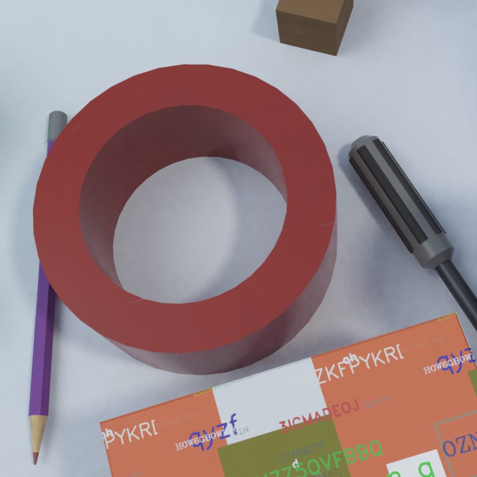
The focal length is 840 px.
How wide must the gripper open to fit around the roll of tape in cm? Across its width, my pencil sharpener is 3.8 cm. 11 centimeters
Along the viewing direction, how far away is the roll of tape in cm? 33.4 centimeters
